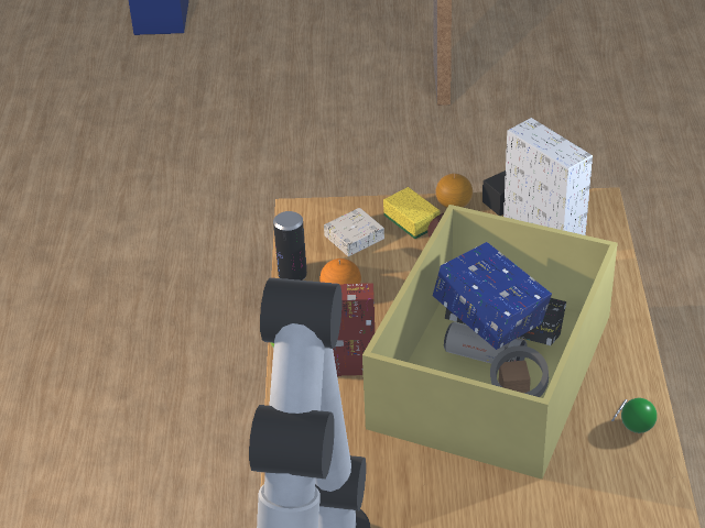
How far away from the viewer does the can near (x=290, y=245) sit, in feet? 8.5 feet
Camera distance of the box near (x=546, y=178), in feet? 8.6 feet
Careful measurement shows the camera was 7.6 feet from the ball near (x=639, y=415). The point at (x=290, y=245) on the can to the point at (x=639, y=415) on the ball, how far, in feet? 2.3 feet
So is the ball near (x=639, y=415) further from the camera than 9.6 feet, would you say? No
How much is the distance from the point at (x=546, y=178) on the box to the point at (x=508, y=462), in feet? 1.9 feet
